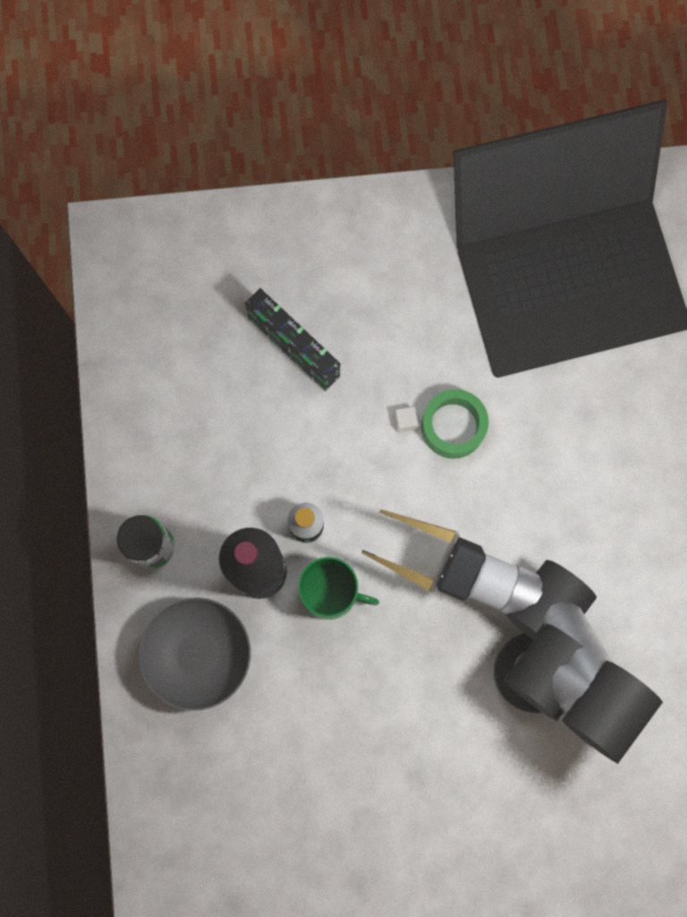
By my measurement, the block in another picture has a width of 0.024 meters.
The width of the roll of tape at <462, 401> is 0.1 meters.
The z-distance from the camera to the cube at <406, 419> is 1.96 meters.
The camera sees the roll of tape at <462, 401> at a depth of 1.97 meters.
